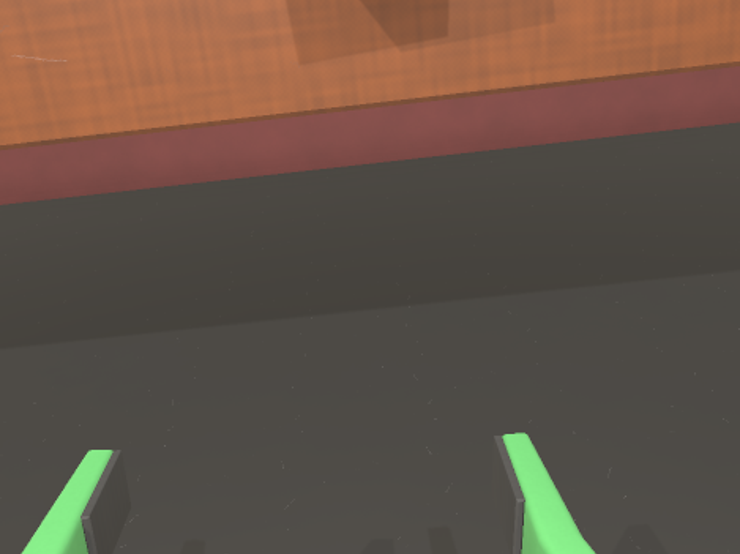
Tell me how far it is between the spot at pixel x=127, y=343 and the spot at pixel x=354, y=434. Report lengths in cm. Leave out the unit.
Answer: 19.9
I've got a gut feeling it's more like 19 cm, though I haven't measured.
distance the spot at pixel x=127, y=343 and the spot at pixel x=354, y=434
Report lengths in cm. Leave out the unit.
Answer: 19.9
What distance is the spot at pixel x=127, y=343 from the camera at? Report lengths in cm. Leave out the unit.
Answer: 45.5
